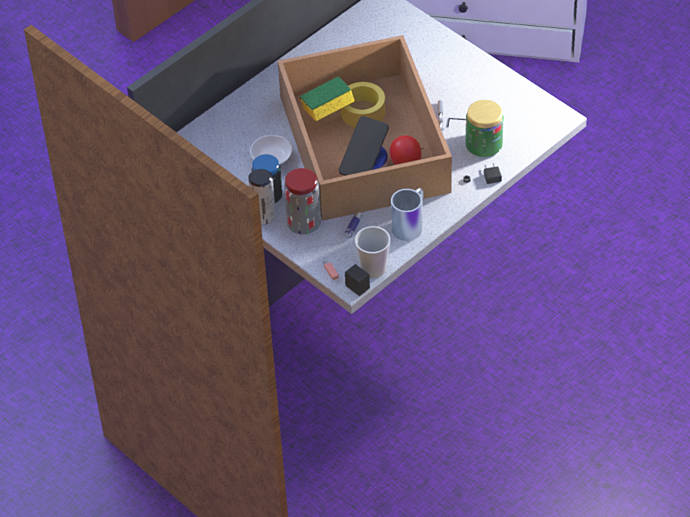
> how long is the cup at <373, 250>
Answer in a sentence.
The overall length of the cup at <373, 250> works out to 0.4 ft.
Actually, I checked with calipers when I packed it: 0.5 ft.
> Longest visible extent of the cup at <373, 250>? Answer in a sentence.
The span of the cup at <373, 250> along its longest direction is 0.5 ft.
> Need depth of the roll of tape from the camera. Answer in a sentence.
The camera is separated from the roll of tape by 23.3 ft.
